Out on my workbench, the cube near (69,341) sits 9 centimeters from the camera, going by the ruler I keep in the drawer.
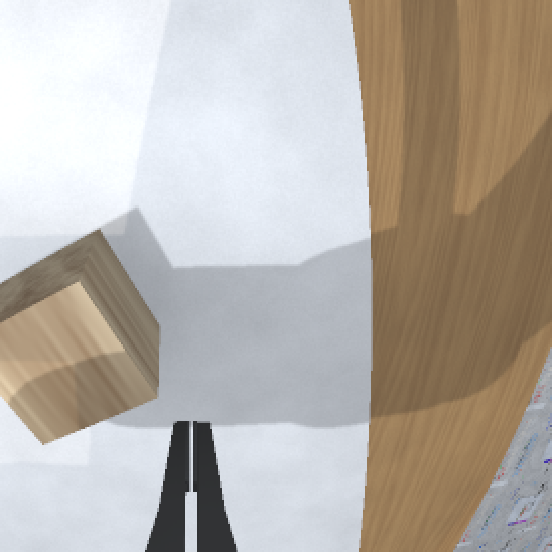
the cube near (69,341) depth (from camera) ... 9 centimeters
